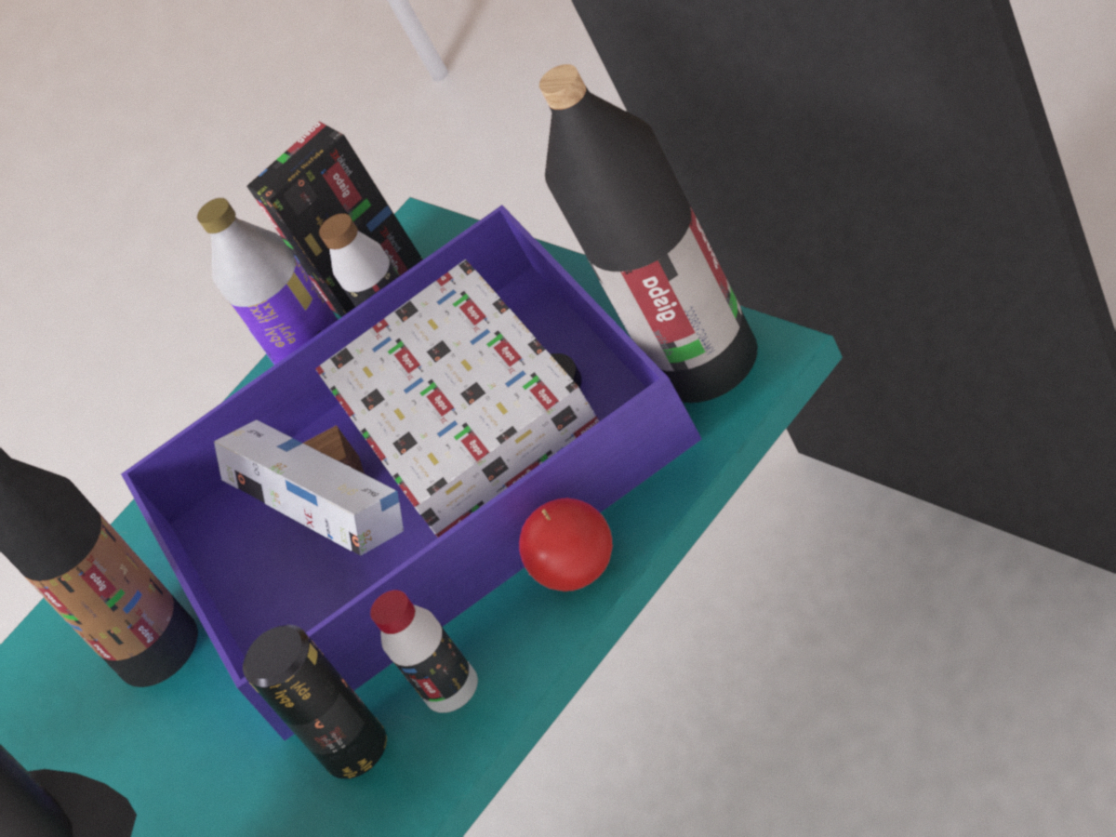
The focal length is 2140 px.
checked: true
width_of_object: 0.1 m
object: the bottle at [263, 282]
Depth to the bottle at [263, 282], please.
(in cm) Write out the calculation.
True size ~ 10.0 cm (given)
Opposite edges: (224, 295), (288, 249)
Size in the image = sqrt((288 - 224)**2 + (295 - 249)**2) = 79 px
Distance = focal length * true size / size in the image = 2140 * 10.0 / 79 = 270.9 cm
